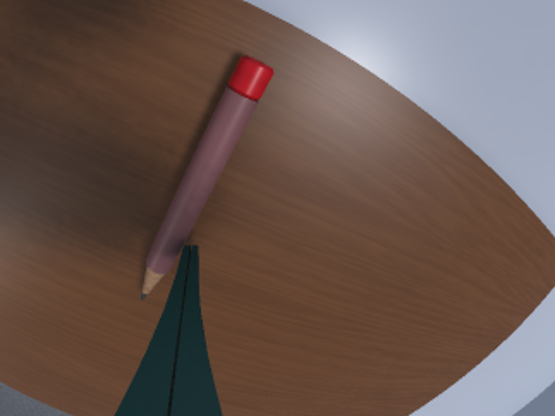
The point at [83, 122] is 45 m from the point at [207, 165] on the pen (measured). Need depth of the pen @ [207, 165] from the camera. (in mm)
91mm
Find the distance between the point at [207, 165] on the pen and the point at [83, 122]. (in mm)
It looks closer to 45mm, so I'd double-check that 45 m.
